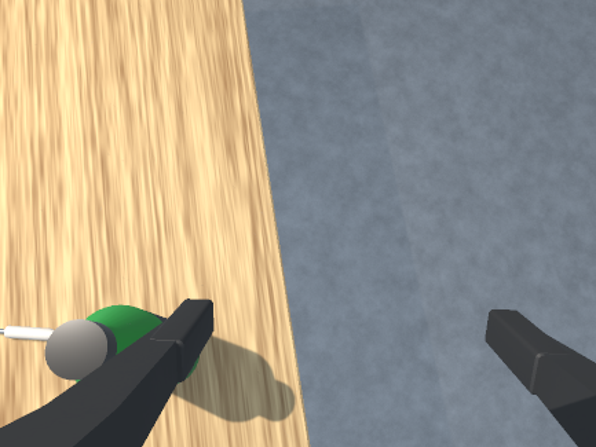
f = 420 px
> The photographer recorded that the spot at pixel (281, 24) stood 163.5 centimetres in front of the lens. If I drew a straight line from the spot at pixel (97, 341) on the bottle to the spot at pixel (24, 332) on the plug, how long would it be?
Straight line: 23.3 centimetres.
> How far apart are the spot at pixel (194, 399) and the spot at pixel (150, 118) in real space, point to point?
Straight line: 30.8 centimetres.
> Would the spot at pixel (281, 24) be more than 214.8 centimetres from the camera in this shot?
No
